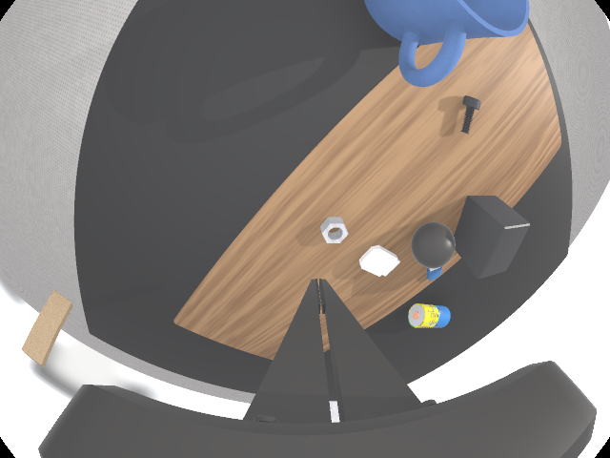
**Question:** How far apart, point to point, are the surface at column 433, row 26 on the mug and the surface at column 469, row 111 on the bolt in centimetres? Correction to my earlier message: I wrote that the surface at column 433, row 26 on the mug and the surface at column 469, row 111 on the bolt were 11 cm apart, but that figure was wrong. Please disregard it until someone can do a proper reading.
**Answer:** 8.8 cm

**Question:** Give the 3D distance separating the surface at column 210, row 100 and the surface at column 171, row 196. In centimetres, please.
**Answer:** 8.1 cm

